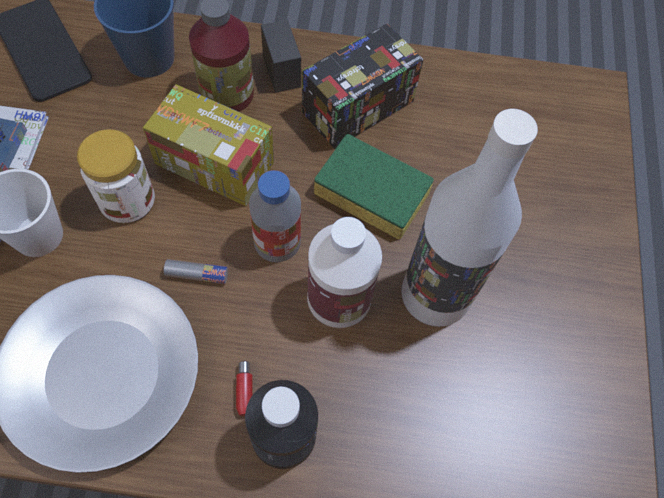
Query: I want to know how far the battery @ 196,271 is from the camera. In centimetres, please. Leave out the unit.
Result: 72.1
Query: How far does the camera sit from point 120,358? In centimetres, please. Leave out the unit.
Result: 69
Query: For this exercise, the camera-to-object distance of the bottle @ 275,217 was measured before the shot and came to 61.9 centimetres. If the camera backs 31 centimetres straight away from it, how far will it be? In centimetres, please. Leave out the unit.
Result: 92.9
